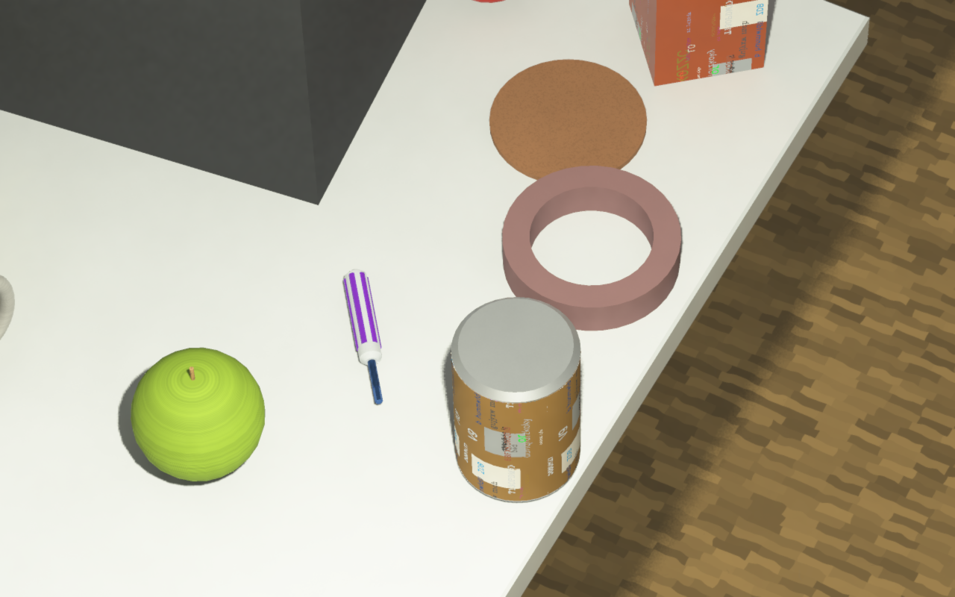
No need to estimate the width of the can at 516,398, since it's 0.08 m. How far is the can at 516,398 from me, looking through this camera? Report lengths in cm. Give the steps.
Physical size ≈ 8.0 cm, as given
Opposite edges: (453, 399), (580, 399)
Apparent size = 580 - 453 = 127 px
Focal length ≈ 3620 px
Depth = focal length × physical size / apparent size = 3620 × 8.0 / 127 = 228.0 cm
